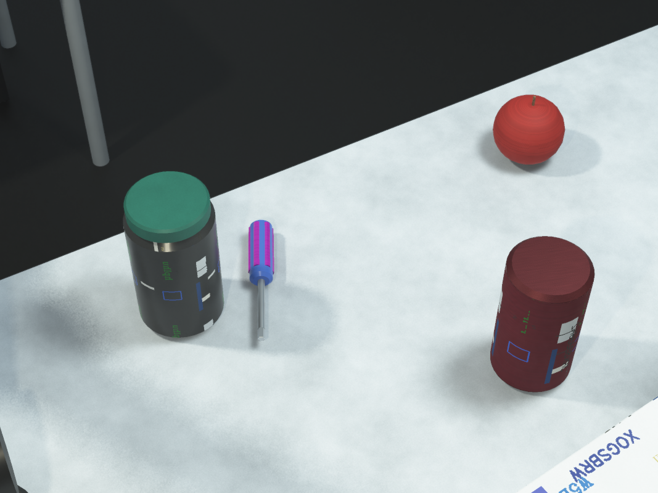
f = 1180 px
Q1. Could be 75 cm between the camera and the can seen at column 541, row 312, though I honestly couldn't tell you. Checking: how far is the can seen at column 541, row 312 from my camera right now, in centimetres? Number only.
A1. 87.4

